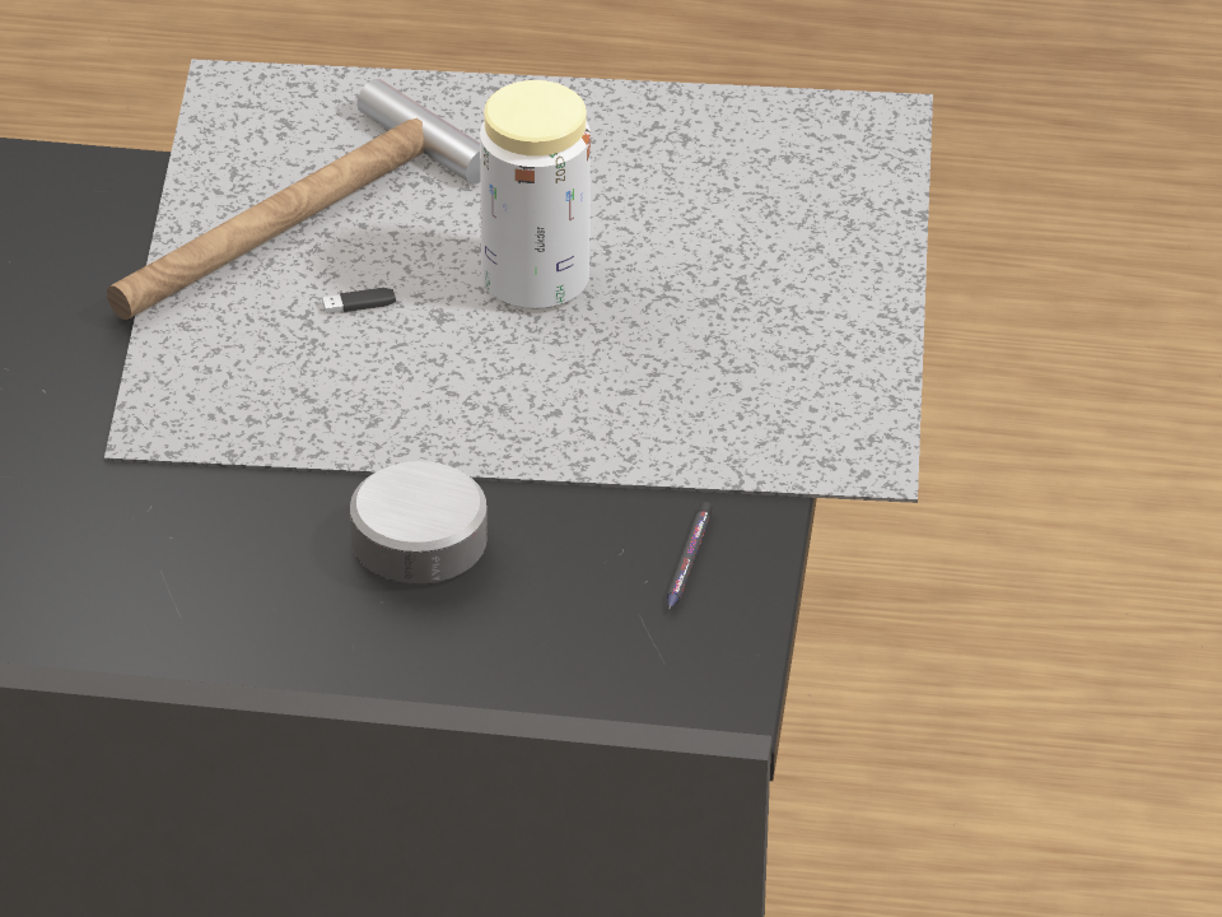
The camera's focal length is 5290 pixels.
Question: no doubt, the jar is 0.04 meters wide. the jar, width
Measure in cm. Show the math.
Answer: Real size = 4.0 cm (given)
No estimate is needed, so the answer is 4.0 cm.
